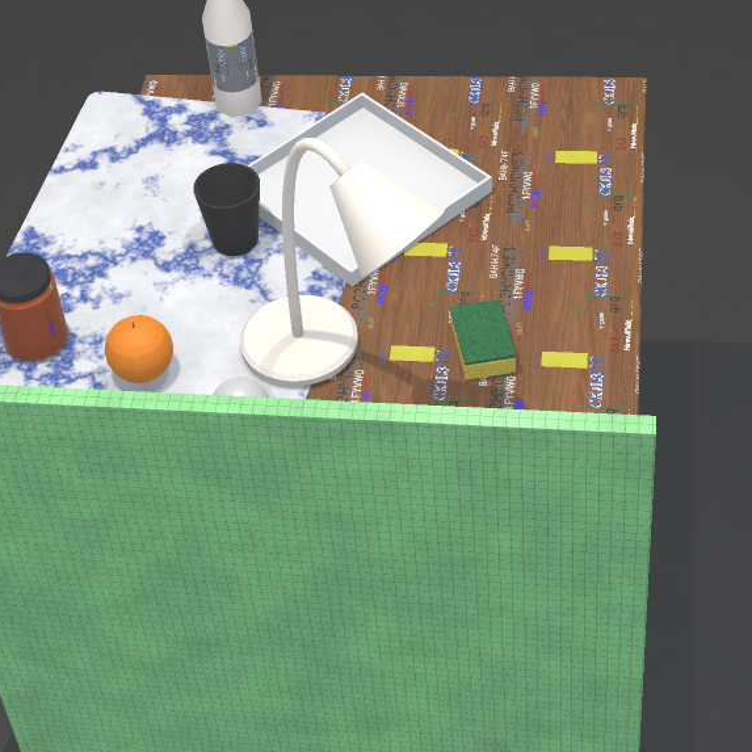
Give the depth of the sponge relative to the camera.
Its depth is about 2.12 meters.
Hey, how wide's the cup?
Roughly 0.07 meters.
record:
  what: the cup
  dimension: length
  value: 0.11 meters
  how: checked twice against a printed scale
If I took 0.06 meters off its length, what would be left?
Going by the figure you gave, it's 0.05 meters.
